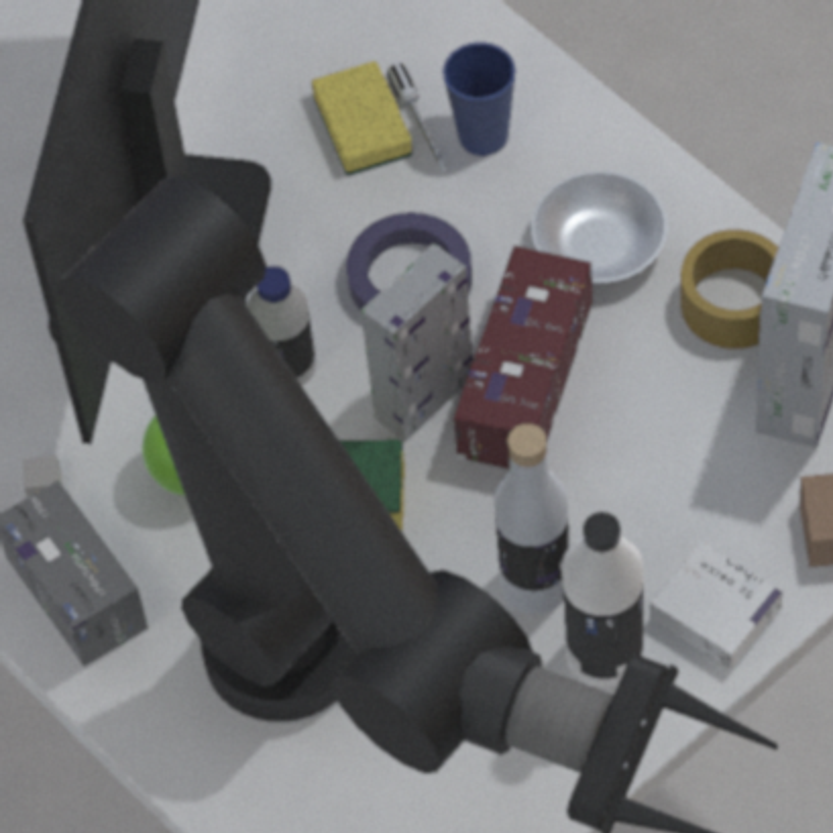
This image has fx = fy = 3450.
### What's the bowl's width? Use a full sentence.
Edge to edge, the bowl spans 0.4ft.

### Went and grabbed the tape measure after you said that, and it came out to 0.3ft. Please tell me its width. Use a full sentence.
The width across the bowl works out to 0.3ft.

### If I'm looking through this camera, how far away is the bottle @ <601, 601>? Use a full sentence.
The camera is separated from the bottle @ <601, 601> by 7.1ft.

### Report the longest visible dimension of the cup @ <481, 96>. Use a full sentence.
The overall length of the cup @ <481, 96> works out to 0.3ft.

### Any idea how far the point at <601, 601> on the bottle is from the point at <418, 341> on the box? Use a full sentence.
The direct distance between the point at <601, 601> on the bottle and the point at <418, 341> on the box works out to 0.8ft.

